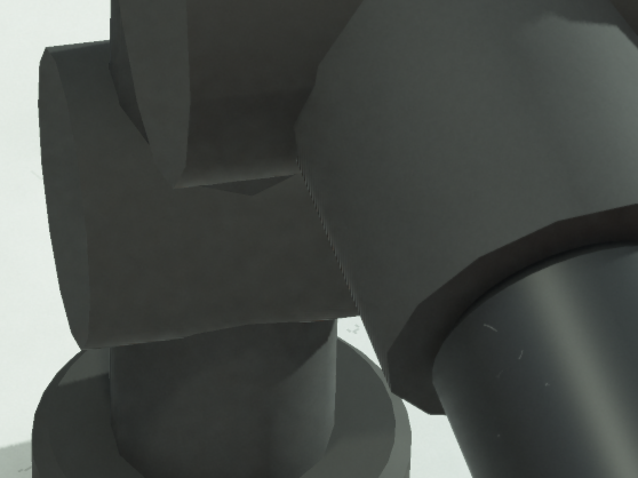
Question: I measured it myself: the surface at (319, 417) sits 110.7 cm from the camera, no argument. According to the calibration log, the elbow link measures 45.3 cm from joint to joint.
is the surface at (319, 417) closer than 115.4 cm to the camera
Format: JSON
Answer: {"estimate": true}

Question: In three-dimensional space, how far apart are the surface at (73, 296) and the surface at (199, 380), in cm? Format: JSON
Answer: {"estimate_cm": 3.3}

